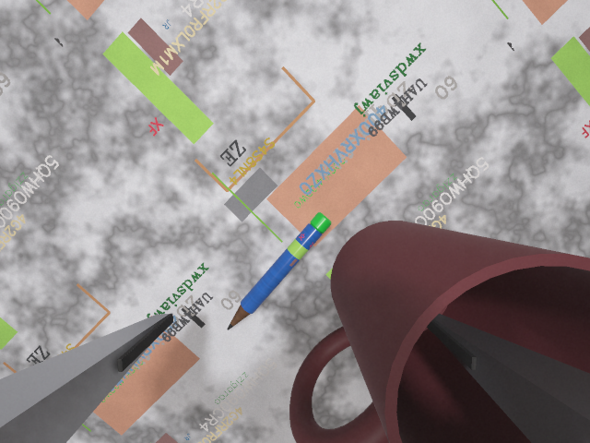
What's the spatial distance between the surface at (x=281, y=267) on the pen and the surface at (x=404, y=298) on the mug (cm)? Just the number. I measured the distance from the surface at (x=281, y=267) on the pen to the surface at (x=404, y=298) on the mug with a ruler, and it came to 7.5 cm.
7.5
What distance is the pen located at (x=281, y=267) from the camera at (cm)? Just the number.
12.8
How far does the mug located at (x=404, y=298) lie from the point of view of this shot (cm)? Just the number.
6.3
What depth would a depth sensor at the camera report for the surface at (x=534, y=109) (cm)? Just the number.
13.1
